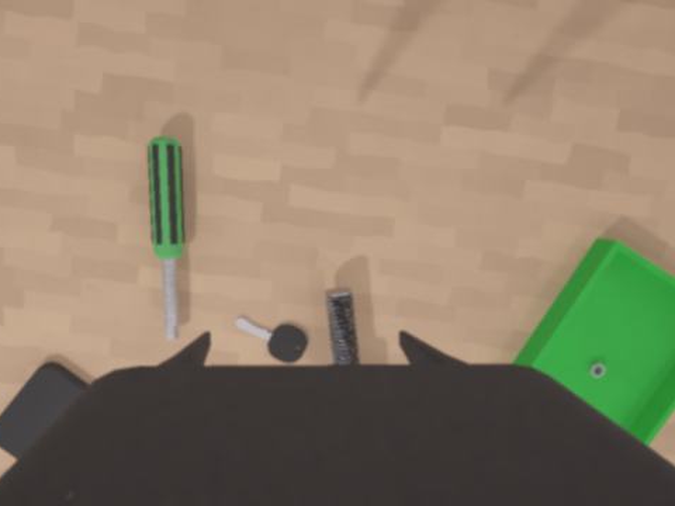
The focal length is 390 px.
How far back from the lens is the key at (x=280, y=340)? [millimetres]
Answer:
282 millimeters
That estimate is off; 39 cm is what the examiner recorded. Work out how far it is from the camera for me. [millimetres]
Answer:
390 millimeters
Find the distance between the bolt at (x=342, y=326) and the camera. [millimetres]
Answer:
368 millimeters
